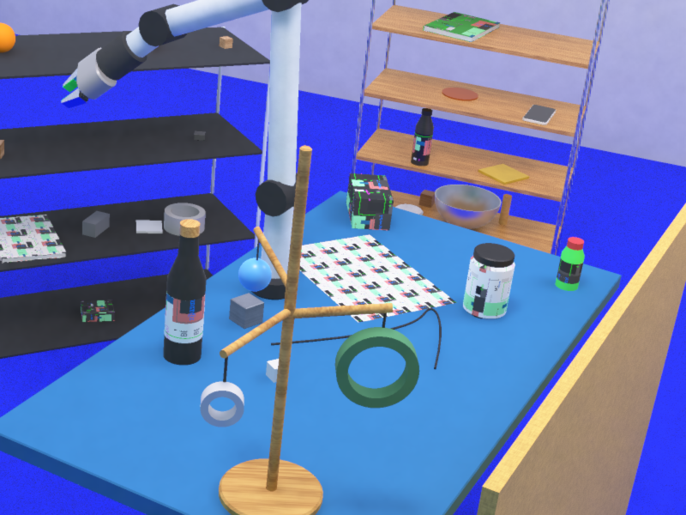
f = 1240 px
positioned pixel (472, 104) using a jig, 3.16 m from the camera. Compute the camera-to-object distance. 3.16 m.
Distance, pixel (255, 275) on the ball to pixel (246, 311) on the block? About 0.43 m.
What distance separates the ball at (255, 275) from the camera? About 1.44 m.
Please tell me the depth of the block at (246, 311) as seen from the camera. About 1.87 m.
